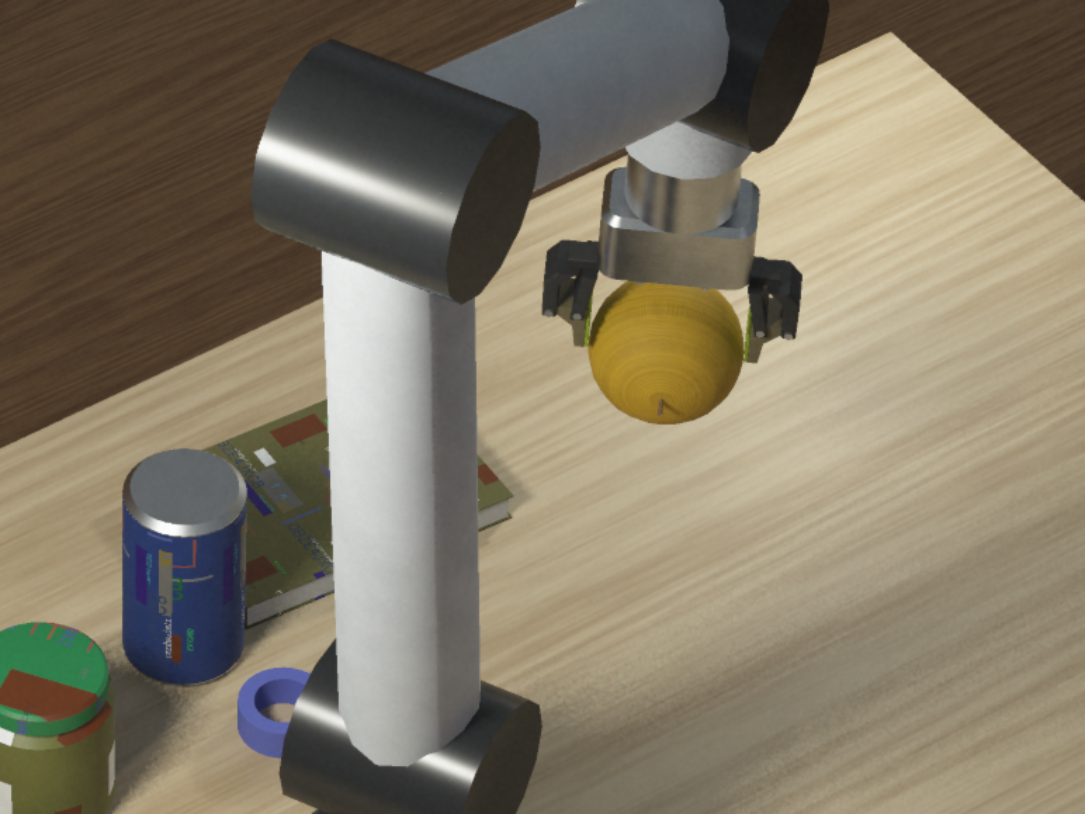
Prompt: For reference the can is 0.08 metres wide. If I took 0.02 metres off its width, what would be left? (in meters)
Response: 0.06 metres

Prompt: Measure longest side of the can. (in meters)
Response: 0.16 metres

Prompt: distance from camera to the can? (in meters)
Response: 4.58 metres

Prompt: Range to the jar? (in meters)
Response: 4.49 metres

